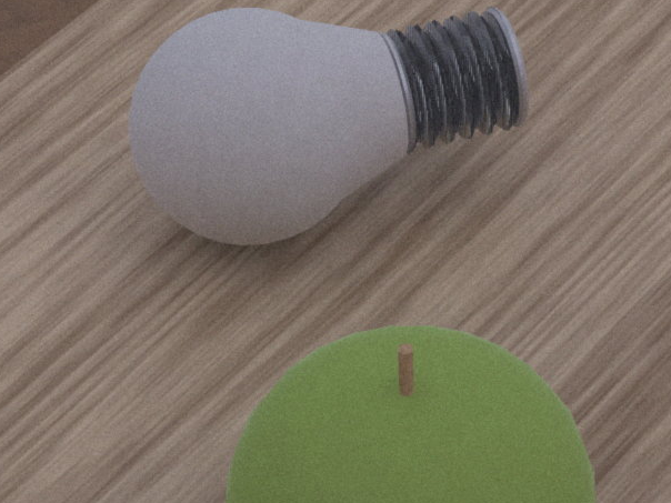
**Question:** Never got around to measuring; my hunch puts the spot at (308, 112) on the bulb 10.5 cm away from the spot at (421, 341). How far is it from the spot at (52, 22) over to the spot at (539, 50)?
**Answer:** approx 235.2 cm

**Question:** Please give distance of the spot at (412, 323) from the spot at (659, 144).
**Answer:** About 7.3 cm.

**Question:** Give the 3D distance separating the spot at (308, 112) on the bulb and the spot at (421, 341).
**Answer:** It's about 8.5 cm.

